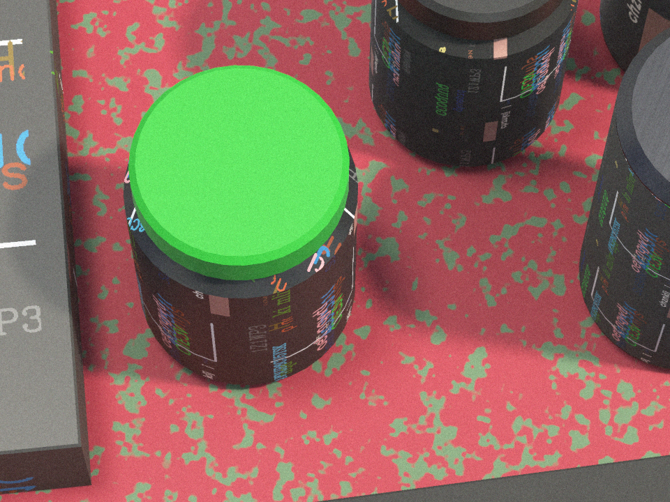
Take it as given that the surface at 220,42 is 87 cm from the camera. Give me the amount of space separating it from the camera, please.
87 cm
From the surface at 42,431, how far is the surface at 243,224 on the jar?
9.5 cm
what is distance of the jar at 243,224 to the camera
73.7 cm
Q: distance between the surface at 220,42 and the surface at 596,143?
12.9 cm
